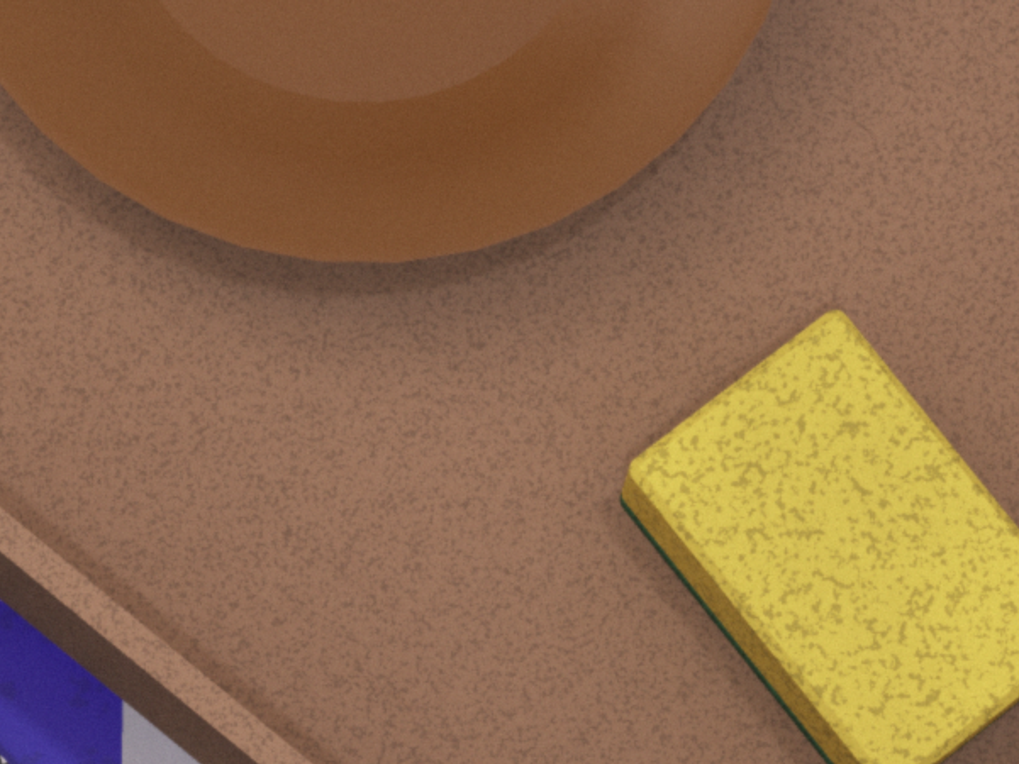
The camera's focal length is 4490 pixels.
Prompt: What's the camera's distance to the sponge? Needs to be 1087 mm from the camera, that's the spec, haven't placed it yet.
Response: 937 mm

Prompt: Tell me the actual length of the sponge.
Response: 89 mm

